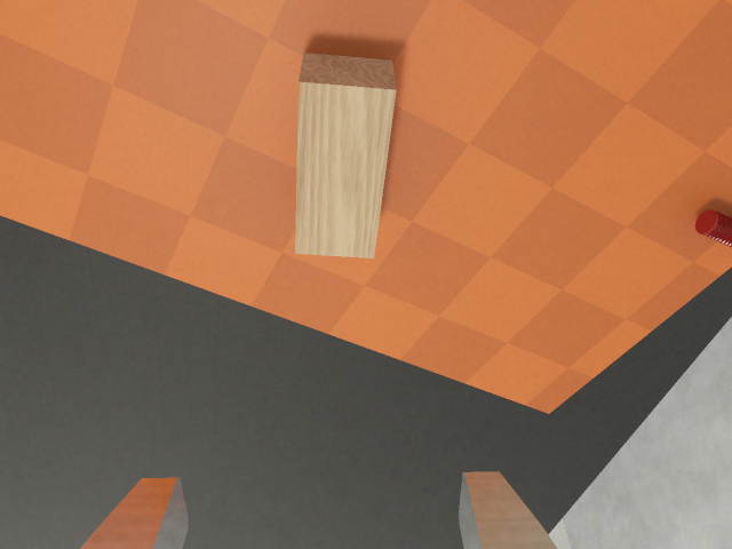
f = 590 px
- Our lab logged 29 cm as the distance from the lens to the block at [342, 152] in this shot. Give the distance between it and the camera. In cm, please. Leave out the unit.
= 29
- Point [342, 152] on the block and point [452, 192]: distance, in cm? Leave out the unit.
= 8.7
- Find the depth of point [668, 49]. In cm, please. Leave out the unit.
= 29.6
